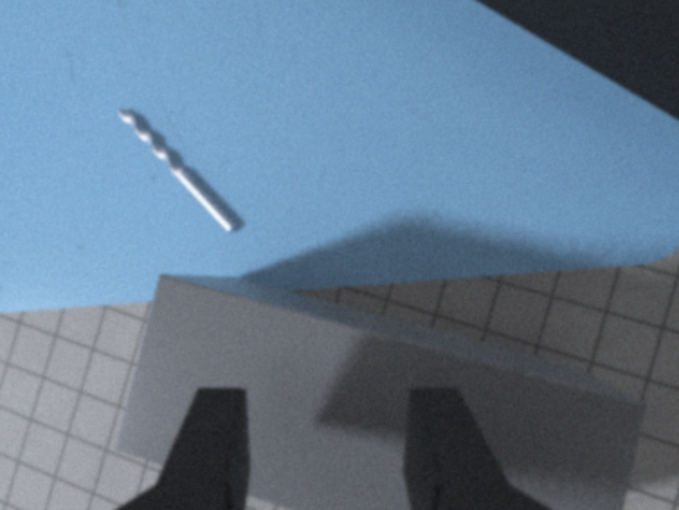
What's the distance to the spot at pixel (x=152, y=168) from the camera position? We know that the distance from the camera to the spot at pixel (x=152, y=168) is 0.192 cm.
Roughly 0.192 m. The 0.192 cm figure must have the wrong number or unit.
